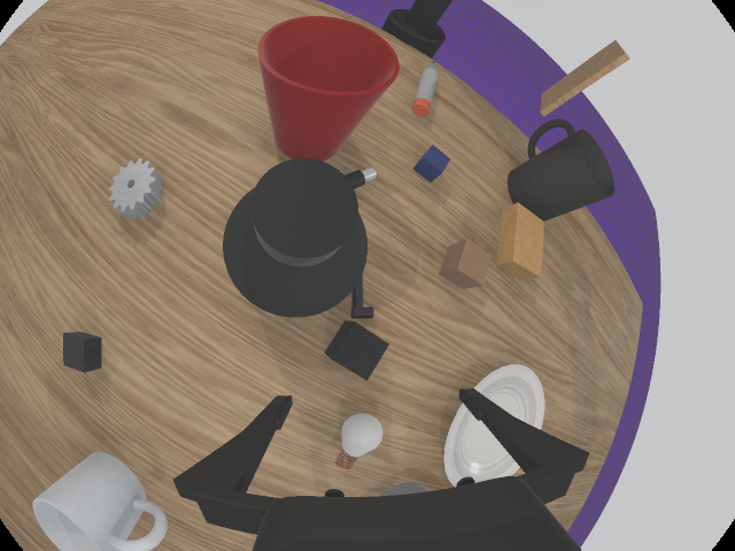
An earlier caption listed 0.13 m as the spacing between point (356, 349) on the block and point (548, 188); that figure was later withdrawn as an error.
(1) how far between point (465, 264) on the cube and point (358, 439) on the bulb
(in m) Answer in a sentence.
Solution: That's roughly 0.154 m.
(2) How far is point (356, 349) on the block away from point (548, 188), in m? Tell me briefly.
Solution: Around 0.245 m, point to point.
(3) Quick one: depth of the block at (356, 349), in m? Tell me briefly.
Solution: Around 0.174 m.
